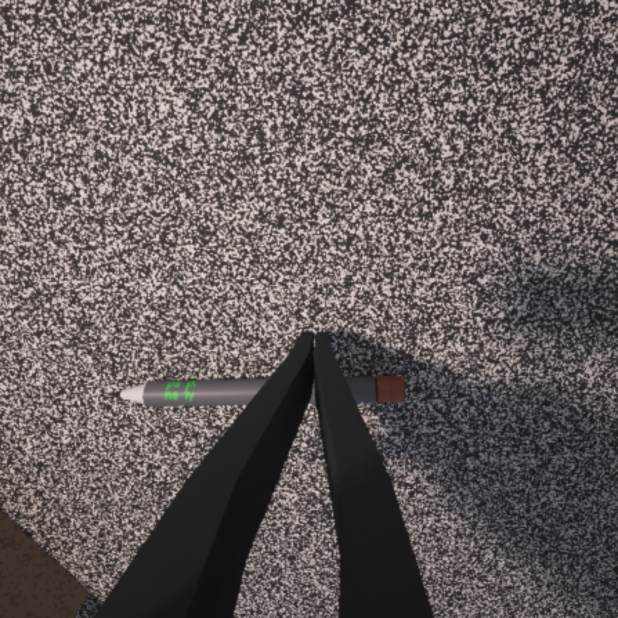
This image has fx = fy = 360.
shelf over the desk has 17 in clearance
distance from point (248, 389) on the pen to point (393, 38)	6 in
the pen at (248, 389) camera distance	6 in
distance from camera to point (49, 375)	7 in
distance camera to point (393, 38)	5 in
